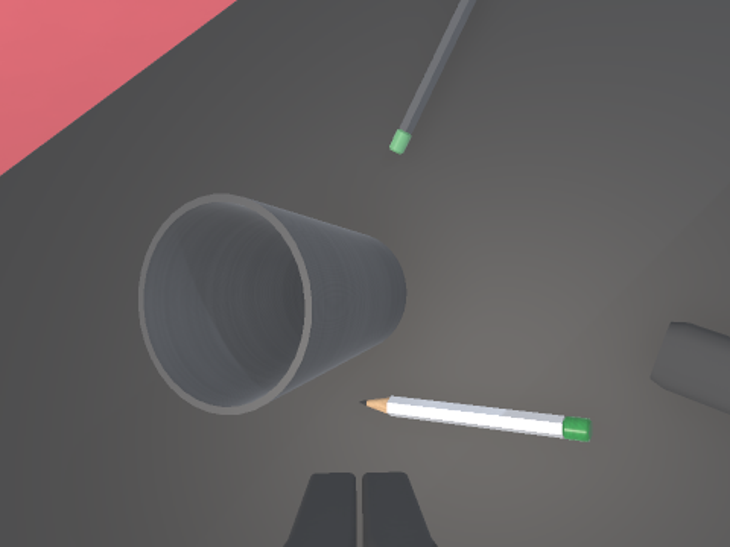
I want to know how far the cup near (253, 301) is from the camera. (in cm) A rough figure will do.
About 34 cm.
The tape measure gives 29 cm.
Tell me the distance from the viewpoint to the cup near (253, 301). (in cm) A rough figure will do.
29 cm.
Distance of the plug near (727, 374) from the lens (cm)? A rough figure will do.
About 23 cm.
